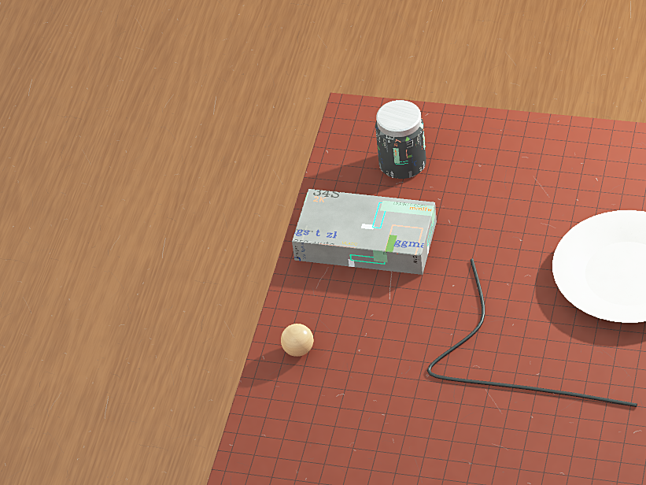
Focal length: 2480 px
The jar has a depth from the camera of 3.41 metres.
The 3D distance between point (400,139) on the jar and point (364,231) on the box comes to 0.15 metres.
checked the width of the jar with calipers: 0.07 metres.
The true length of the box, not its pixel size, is 0.2 metres.
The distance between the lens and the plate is 3.63 metres.
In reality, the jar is 0.07 metres wide.
